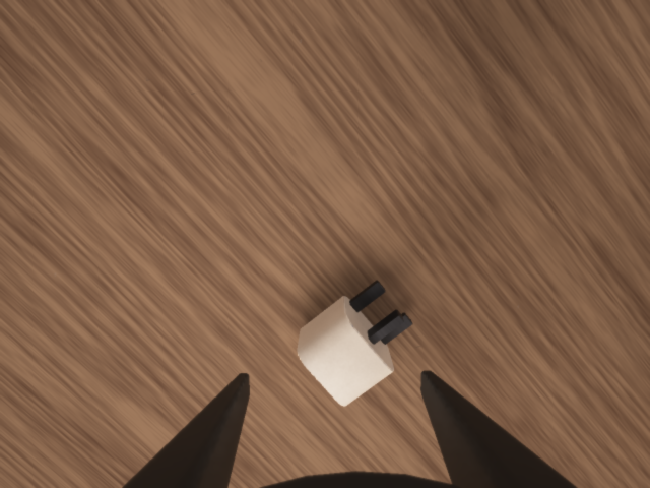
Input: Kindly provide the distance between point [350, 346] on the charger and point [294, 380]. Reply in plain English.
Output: From point [350, 346] on the charger to point [294, 380] it is 5.9 cm.
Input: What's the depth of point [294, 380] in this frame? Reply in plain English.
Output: The camera depth at point [294, 380] is 23.6 cm.
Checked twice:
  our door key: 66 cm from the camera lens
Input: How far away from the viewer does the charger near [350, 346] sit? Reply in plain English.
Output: The charger near [350, 346] is at a depth of 19.3 cm.
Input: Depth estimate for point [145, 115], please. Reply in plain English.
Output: In camera coordinates, point [145, 115] has a depth of 20.5 cm.
